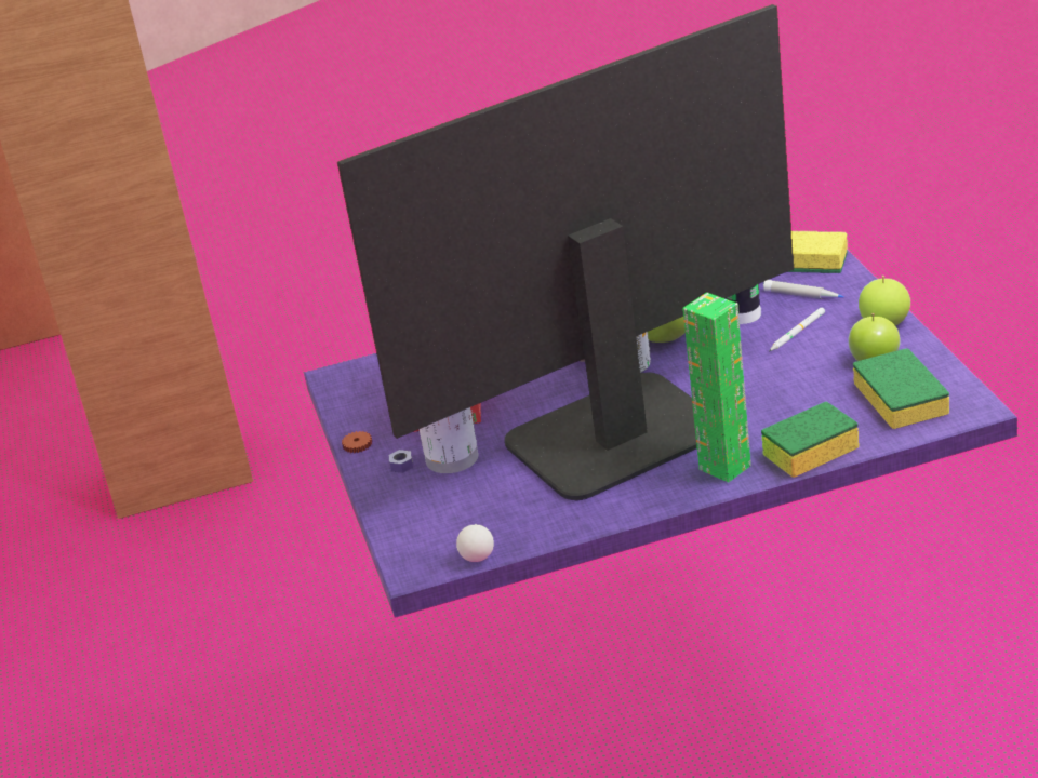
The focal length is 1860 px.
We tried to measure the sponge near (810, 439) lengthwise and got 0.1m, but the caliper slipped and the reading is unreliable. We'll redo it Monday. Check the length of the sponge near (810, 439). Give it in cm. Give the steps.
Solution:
Depth ≈ 206.8 cm
Opposite edges: (767, 458), (852, 420)
Apparent span = √((852 − 767)² + (458 − 420)²) = 93 px
Real span = depth × apparent span / focal length = 206.8 × 93 / 1860 = 10.3 cm
